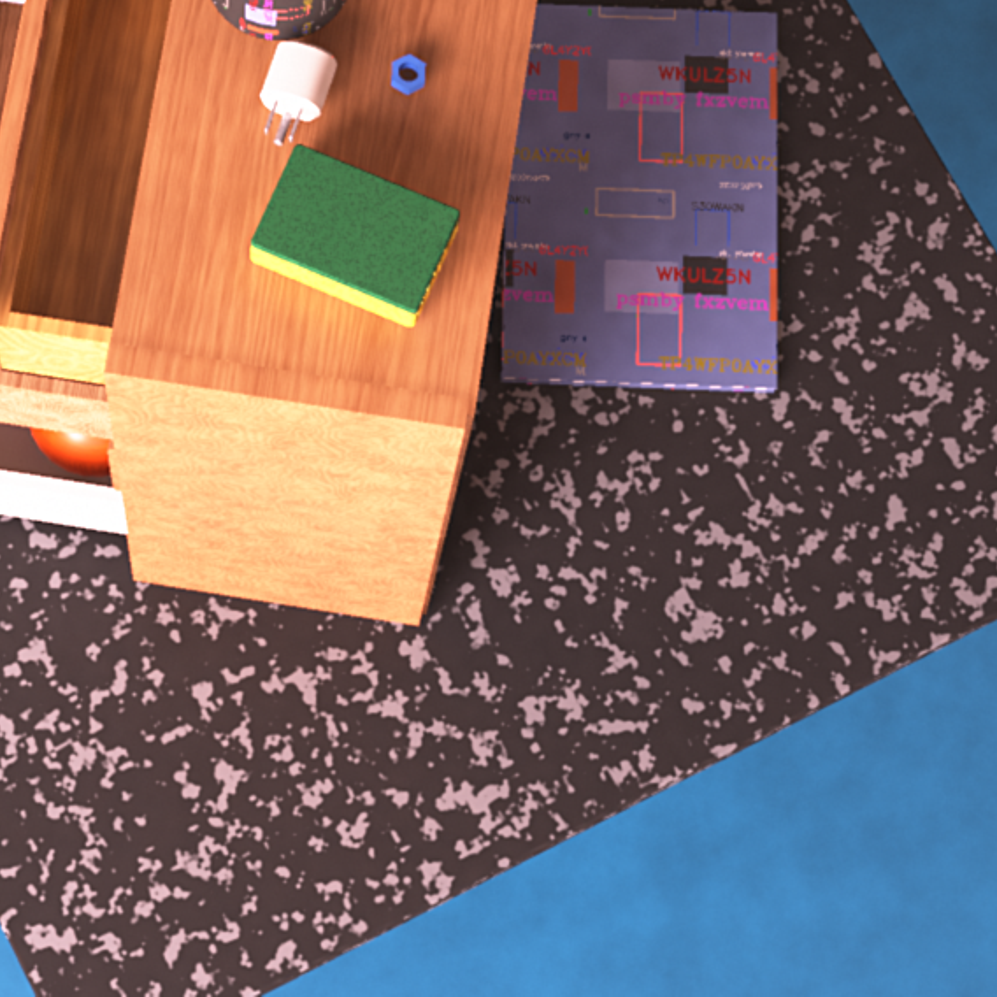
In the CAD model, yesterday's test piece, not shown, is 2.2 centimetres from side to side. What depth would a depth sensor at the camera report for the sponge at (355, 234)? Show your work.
True span ≈ 6.1 cm
Edge pixels: (330, 291), (378, 176)
Span in pixels = sqrt((378 - 330)^2 + (291 - 176)^2) = 125 px
Focal length ≈ 3430 px
Distance = focal length * true span / span in pixels = 3430 * 6.1 / 125 = 167.4 cm
